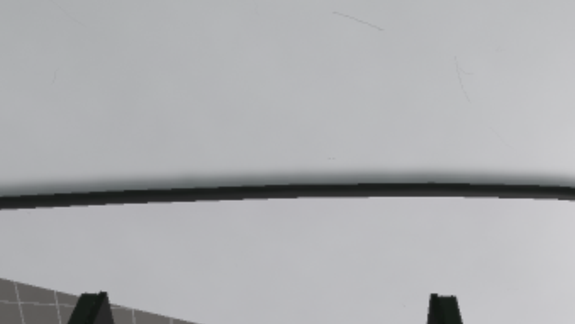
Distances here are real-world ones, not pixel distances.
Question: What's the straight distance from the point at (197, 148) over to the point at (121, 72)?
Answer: From the point at (197, 148) to the point at (121, 72) it is 1.7 inches.

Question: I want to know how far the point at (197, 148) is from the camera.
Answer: The depth at the point at (197, 148) is 10.8 inches.

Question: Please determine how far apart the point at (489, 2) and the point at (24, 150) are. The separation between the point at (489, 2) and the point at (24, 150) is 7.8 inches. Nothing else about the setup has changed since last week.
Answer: The straight-line distance between the point at (489, 2) and the point at (24, 150) is 7.8 inches.

